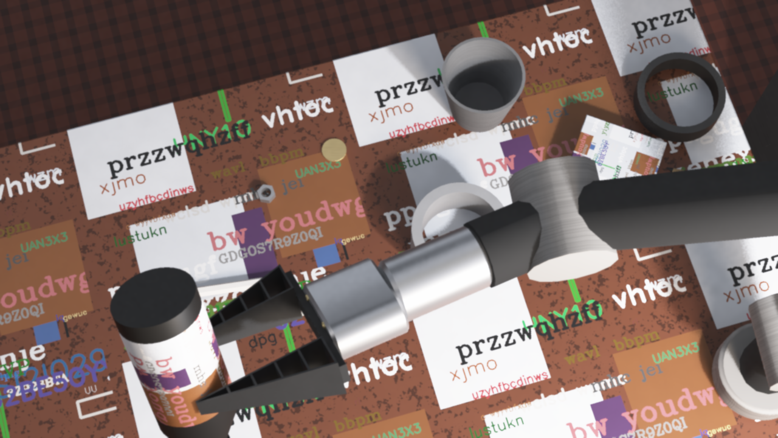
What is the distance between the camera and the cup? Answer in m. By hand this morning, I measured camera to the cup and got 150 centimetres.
1.5 metres
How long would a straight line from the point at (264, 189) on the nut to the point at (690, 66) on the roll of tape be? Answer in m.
Roughly 0.47 metres
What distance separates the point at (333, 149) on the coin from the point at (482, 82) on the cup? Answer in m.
Roughly 0.18 metres
